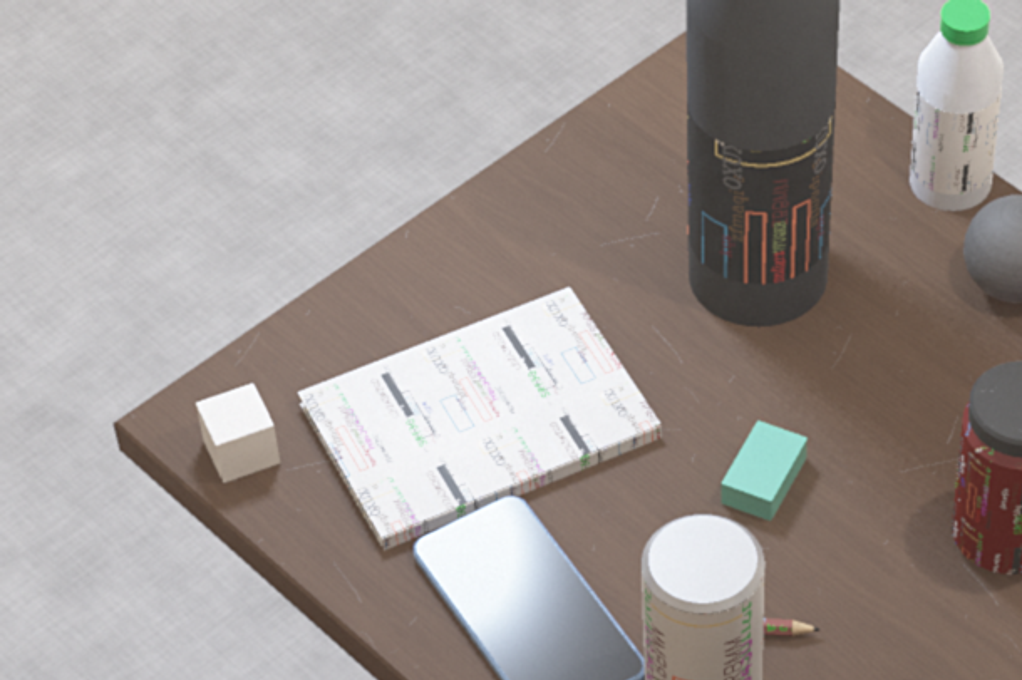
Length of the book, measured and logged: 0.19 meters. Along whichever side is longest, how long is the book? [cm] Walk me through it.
Physical span ≈ 19.0 cm (your figure)
No estimate is needed, so the answer is 19.0 cm.
